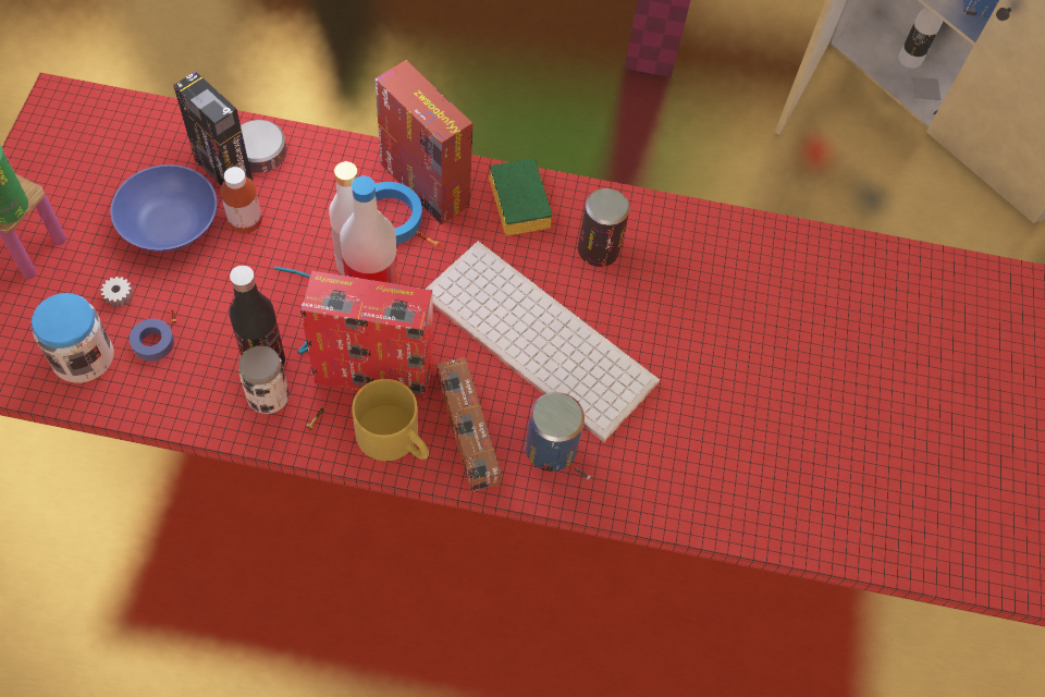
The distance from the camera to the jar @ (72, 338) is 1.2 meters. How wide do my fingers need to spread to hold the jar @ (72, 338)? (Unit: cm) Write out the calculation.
Depth ≈ 120.0 cm (your figure)
Edges: (42, 352), (102, 322)
Apparent size = √((102 − 42)² + (352 − 322)²) = 67 px
Focal length ≈ 1200 px
Real size = depth × apparent size / focal length = 120.0 × 67 / 1200 = 6.7 cm
